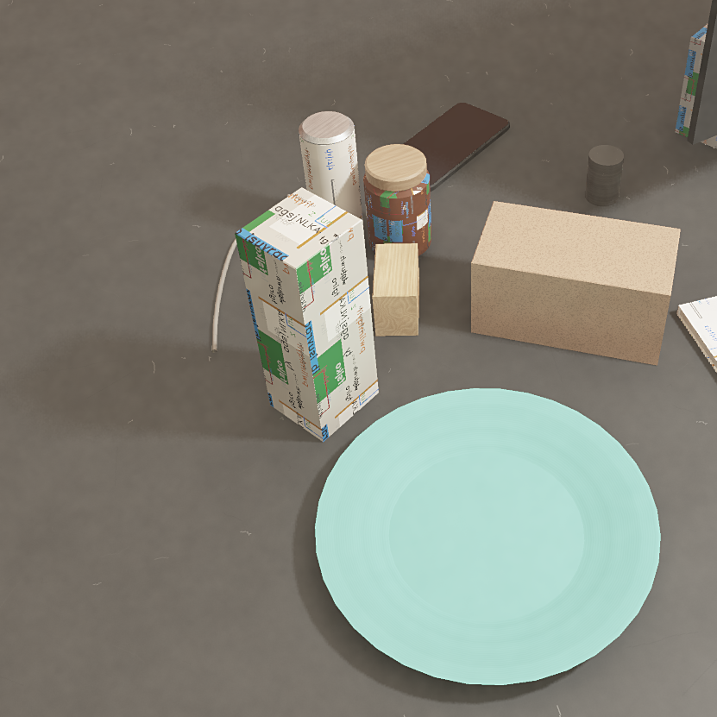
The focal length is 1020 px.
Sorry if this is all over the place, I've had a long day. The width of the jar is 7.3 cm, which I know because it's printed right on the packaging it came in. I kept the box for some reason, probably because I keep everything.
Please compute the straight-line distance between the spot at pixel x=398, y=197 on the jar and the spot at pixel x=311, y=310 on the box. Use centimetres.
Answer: I get 27.3 cm.
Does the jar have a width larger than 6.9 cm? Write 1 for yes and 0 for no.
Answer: 1
